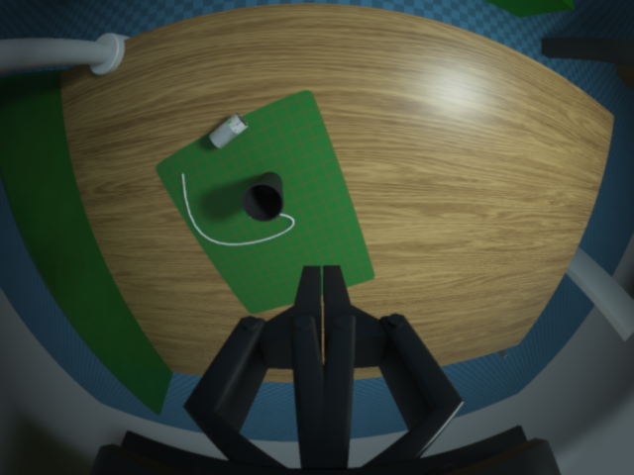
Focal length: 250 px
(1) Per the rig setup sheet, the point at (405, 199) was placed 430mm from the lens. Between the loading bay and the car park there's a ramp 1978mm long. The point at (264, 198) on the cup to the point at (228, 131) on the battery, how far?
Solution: It comes to 122mm.
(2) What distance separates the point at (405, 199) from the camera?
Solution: Depth: 430mm.
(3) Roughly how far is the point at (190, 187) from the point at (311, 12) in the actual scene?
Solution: Straight line: 350mm.
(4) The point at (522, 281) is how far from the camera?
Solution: 572mm from the camera.
